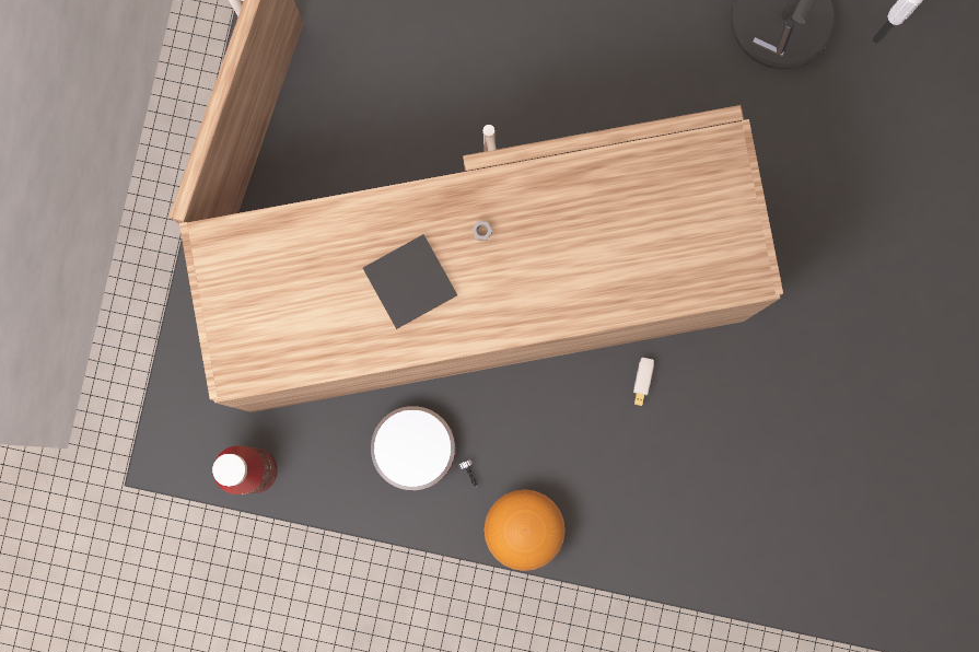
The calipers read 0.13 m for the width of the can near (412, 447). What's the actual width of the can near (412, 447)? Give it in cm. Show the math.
True size ≈ 13.0 cm, as given
There's nothing to calculate: the width is 13.0 cm.
